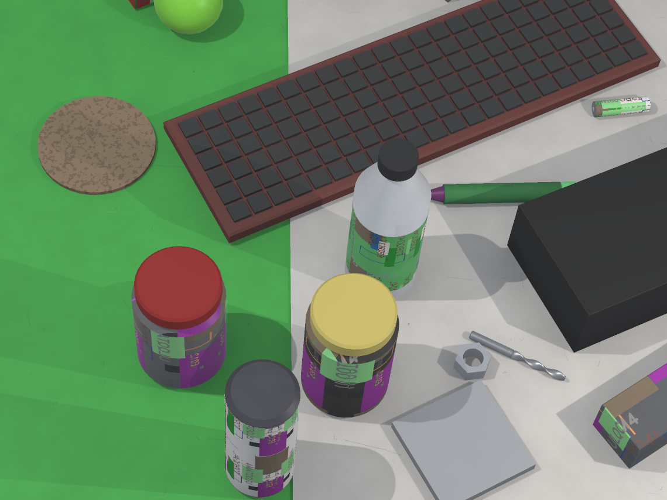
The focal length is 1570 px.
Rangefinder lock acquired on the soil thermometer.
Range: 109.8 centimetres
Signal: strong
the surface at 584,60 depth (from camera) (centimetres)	141.9
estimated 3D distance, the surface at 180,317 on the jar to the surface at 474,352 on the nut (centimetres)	25.6
